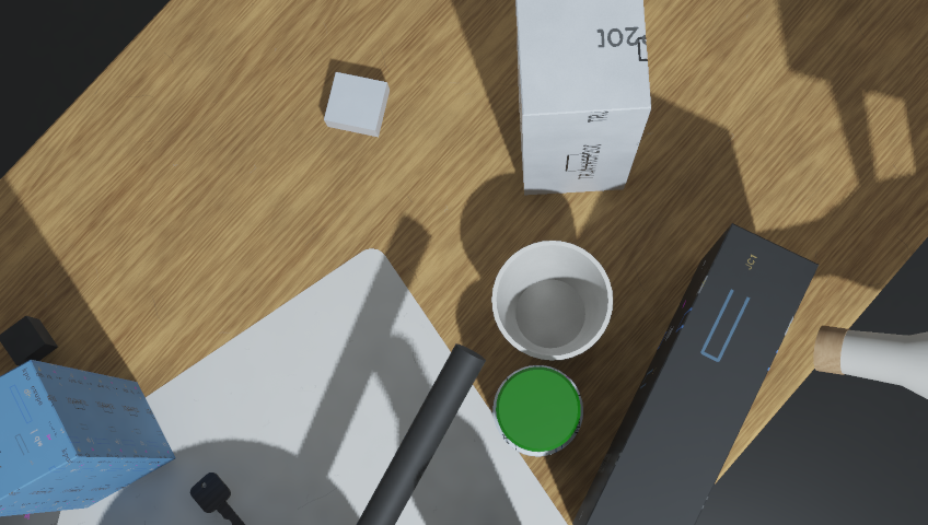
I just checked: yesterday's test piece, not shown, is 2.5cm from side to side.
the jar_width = 6cm
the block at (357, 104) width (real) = 4cm
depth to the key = 93cm
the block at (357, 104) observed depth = 95cm
